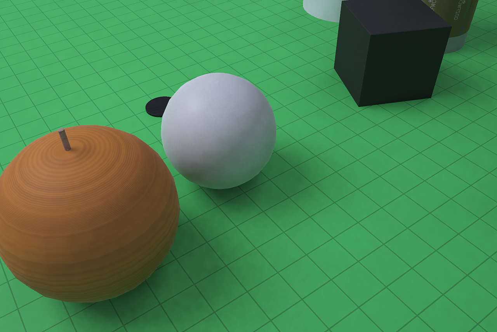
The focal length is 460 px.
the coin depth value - 13.5 inches
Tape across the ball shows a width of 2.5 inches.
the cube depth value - 12.4 inches
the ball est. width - 2.5 inches
